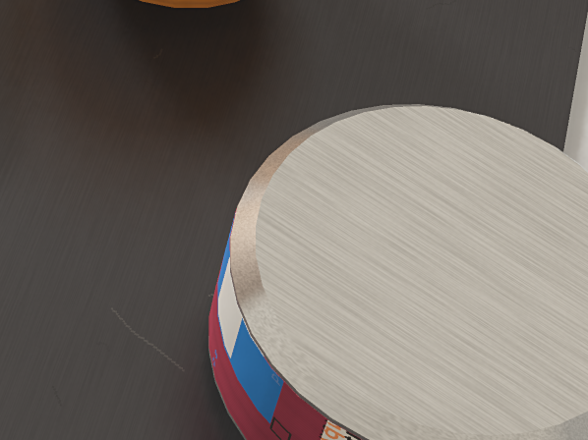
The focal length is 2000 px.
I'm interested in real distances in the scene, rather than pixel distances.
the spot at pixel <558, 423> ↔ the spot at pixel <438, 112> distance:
7.4 cm.
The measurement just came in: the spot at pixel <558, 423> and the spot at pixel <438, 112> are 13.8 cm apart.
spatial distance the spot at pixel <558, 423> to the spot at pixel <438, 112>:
13.8 cm.
